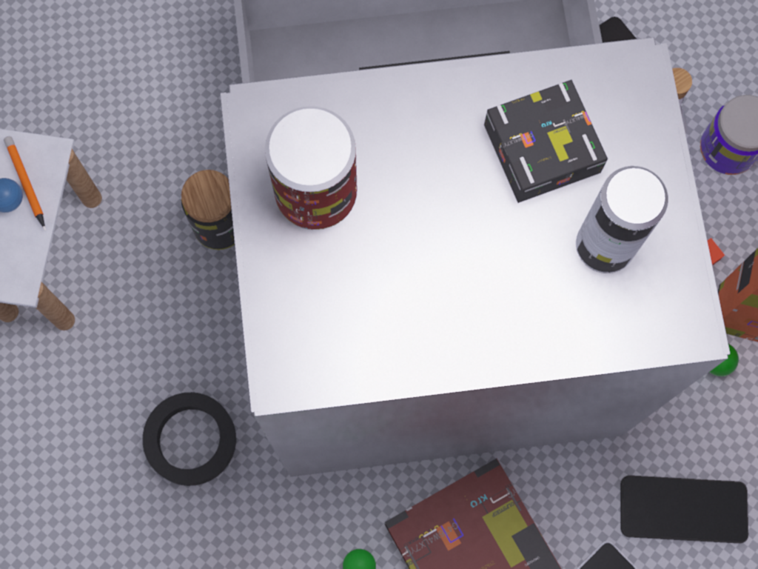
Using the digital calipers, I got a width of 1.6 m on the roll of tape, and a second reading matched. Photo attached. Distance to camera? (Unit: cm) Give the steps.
1.6 m can't be right, so I'll go by the picture.
Actual size ≈ 11.1 cm
Edges: (156, 472), (222, 406)
Apparent size = √((222 - 156)² + (472 - 406)²) = 93 px
Focal length ≈ 1230 px
Depth = focal length · actual size / apparent size = 1230 · 11.1 / 93 = 146.8 cm
